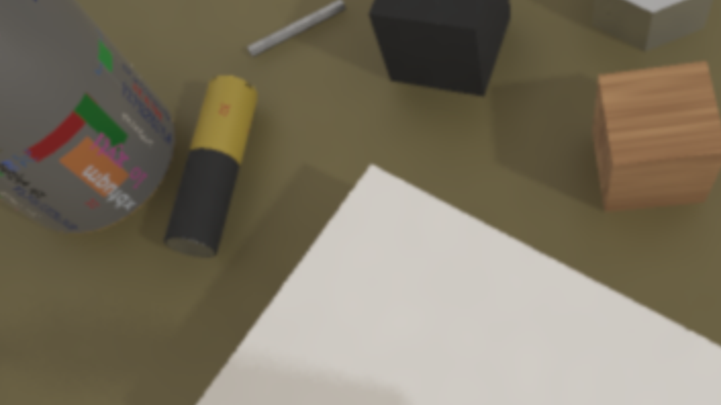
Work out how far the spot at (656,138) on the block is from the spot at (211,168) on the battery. about 0.145 m
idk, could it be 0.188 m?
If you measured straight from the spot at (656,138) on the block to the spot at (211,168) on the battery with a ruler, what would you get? about 0.145 m
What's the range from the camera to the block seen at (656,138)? about 0.199 m
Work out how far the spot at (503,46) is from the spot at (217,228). about 0.123 m
